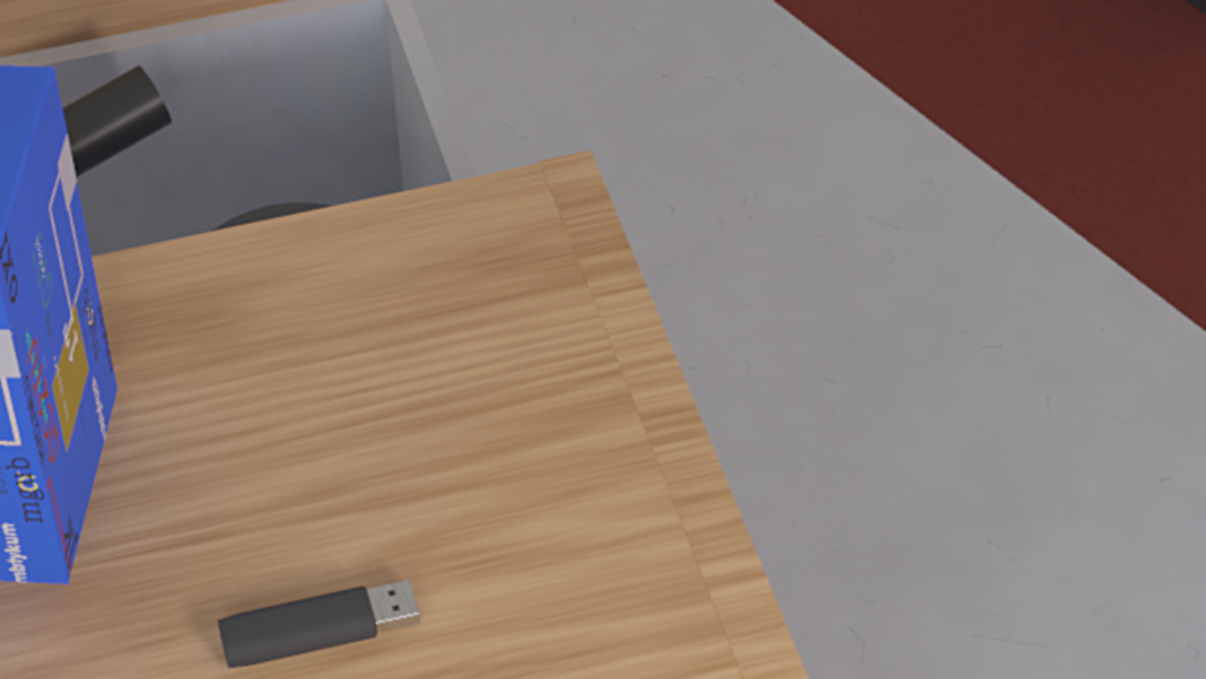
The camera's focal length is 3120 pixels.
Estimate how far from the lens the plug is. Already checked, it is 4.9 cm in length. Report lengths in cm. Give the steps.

Real size: about 4.9 cm, as given
Edges: (222, 644), (414, 601)
Size in the image = sqrt((414 - 222)^2 + (644 - 601)^2) = 197 px
Depth = focal length * real size / size in the image = 3120 * 4.9 / 197 = 77.6 cm
